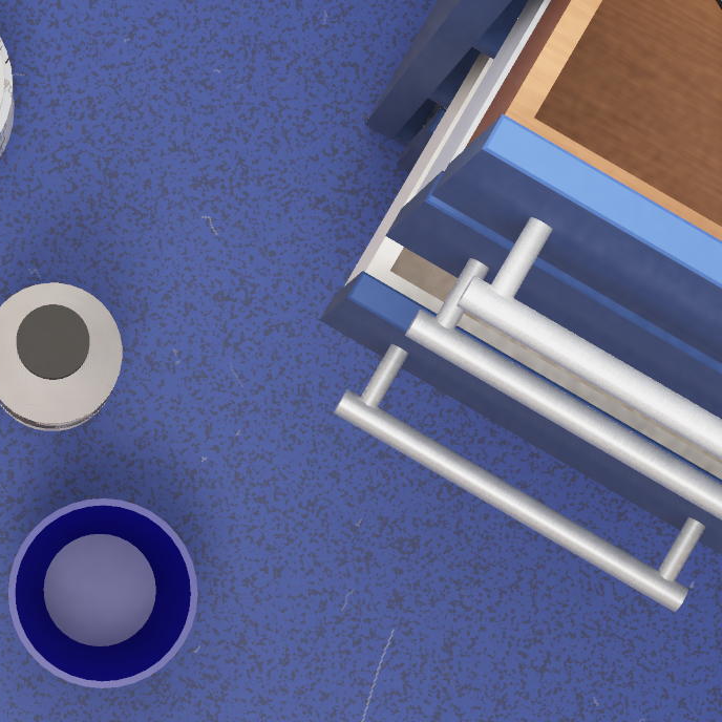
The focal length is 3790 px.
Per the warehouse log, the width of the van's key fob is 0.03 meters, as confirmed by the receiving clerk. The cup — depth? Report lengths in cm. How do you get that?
Actual span: about 8.3 cm
Opposite edges: (8, 593), (196, 593)
Span in the image = 196 - 8 = 188 px
Distance = focal length * actual span / span in the image = 3790 * 8.3 / 188 = 167.3 cm
